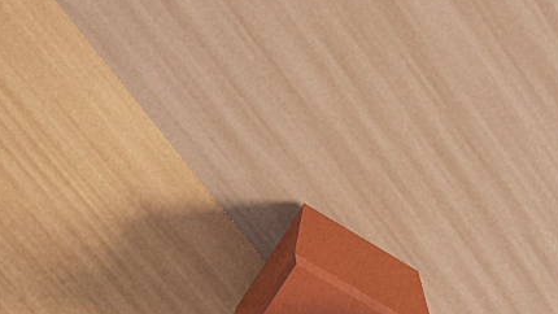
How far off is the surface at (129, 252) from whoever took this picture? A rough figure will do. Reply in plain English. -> The surface at (129, 252) sits about 0.16 m away.
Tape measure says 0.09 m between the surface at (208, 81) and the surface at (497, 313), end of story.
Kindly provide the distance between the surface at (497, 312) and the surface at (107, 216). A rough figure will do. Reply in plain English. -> Straight line: 0.1 m.
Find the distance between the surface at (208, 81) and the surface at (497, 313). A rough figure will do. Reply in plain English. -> It comes to 0.09 m.
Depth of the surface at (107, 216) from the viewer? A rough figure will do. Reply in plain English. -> That's 0.16 m.
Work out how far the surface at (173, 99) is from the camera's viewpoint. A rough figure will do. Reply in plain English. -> Depth: 0.15 m.
